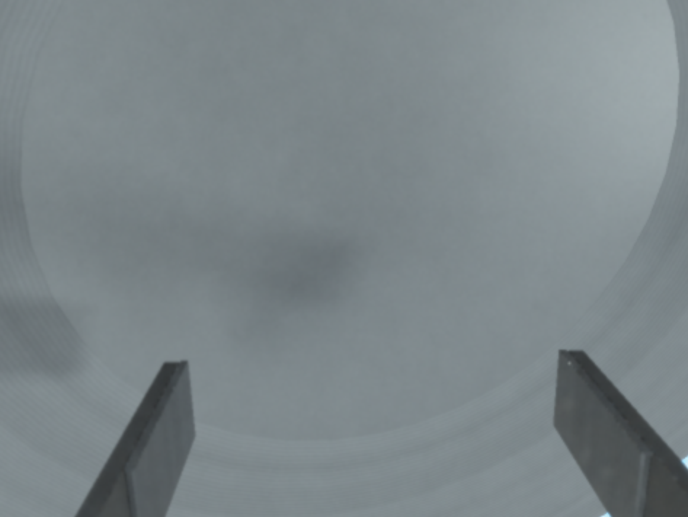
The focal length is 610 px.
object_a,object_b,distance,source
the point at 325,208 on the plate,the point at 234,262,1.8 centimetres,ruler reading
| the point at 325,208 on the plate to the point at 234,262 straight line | 1.8 centimetres. |
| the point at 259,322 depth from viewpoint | 11.3 centimetres. |
